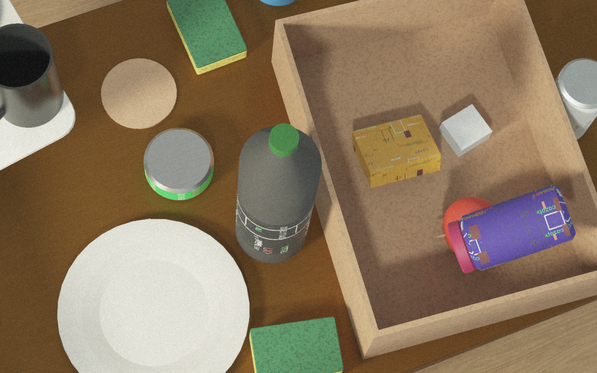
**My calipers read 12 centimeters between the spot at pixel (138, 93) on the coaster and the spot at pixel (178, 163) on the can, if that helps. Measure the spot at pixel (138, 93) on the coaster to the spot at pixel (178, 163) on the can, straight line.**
12 centimeters

